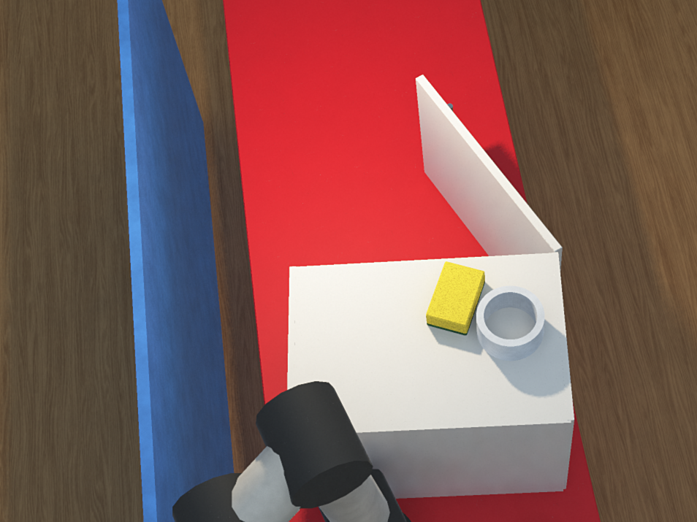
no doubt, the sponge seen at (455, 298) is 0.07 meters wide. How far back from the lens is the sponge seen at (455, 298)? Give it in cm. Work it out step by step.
Actual span ~ 7.0 cm (given)
Edge pixels: (434, 291), (476, 305)
Apparent span = sqrt((476 - 434)**2 + (305 - 291)**2) = 44 px
Focal length ~ 1330 px
Depth = focal length * actual span / apparent span = 1330 * 7.0 / 44 = 211.6 cm
